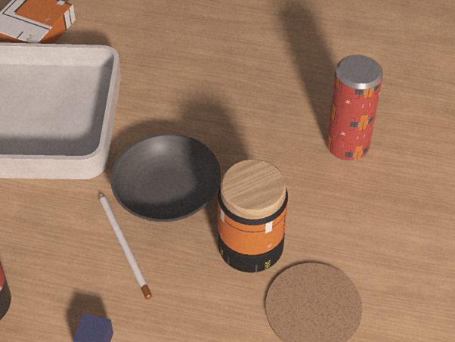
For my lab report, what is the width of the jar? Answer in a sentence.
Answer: The span of the jar from edge to edge is 0.069 meters.
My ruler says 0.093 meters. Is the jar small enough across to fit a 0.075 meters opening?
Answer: No.
